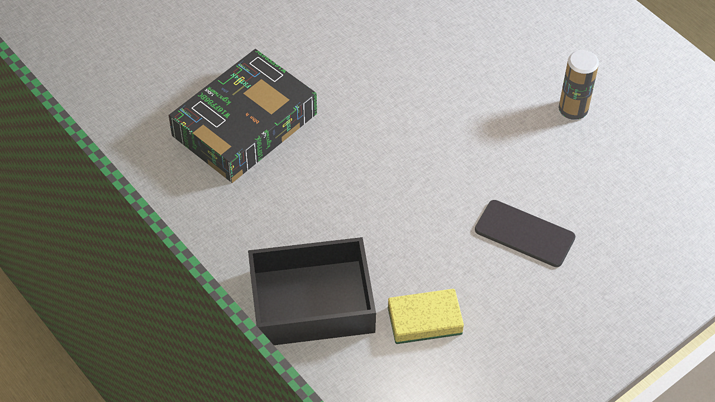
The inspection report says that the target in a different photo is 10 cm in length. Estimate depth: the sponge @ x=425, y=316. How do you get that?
Actual span ≈ 11.1 cm
Endpoints: (390, 321), (459, 311)
Span in pixels = √((459 - 390)² + (321 - 311)²) = 70 px
Focal length ≈ 1370 px
Depth = focal length × actual span / span in pixels = 1370 × 11.1 / 70 = 217.2 cm
